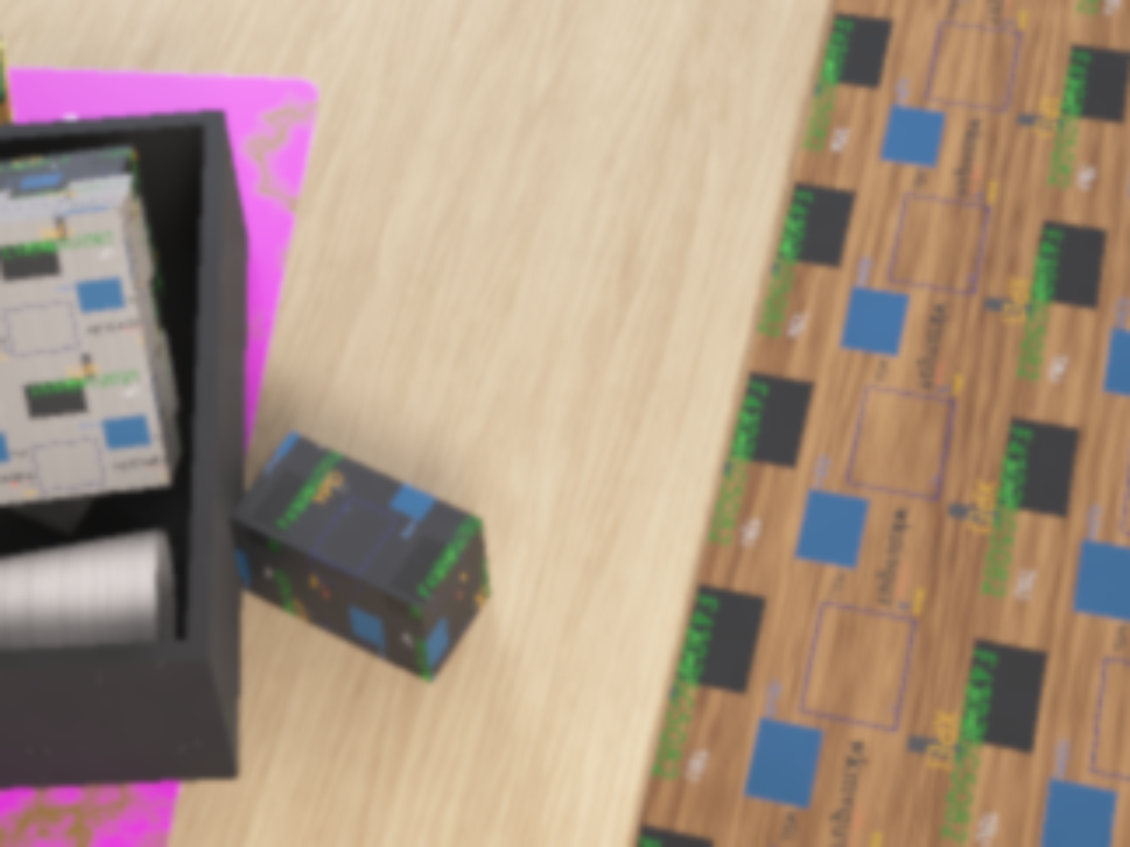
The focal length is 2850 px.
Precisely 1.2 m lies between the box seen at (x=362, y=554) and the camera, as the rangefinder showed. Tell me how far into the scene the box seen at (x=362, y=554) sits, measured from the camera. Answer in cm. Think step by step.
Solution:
Distance ≈ 120.0 cm (as stated)
No estimate is needed, so the answer is 120.0 cm.
